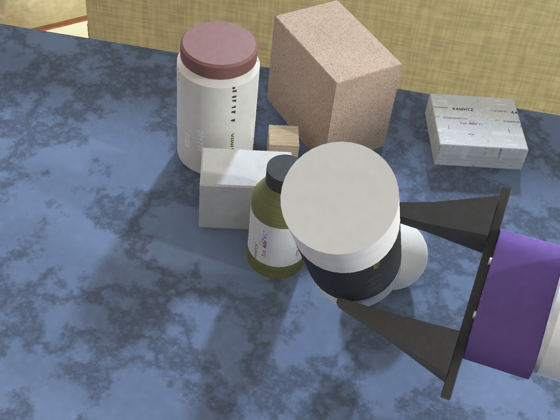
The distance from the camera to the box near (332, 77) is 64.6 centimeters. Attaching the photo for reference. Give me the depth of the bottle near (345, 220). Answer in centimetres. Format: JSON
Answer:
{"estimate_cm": 38}
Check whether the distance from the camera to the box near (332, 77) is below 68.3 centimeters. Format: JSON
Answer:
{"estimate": true}
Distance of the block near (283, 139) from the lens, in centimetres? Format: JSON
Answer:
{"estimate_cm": 68.8}
